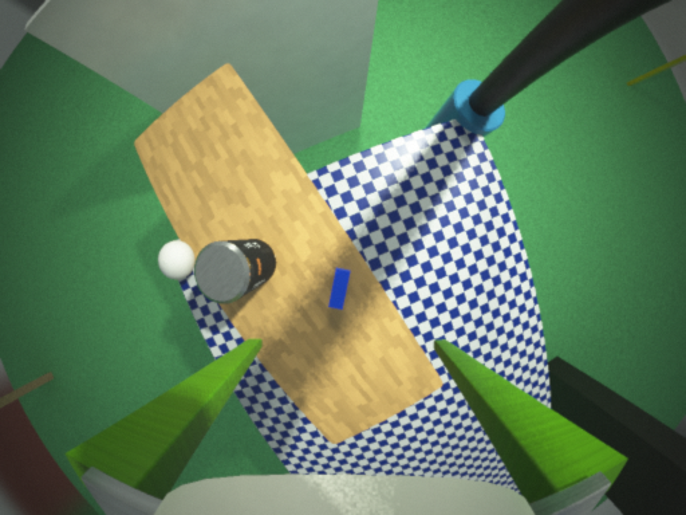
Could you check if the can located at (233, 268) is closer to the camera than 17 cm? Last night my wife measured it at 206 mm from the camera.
No

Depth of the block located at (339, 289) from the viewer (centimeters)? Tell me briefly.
28.6 cm from the camera.

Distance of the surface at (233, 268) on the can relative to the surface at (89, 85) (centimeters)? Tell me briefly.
I get 182.7 cm.

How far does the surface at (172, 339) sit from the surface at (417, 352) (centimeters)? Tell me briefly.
I get 112 cm.

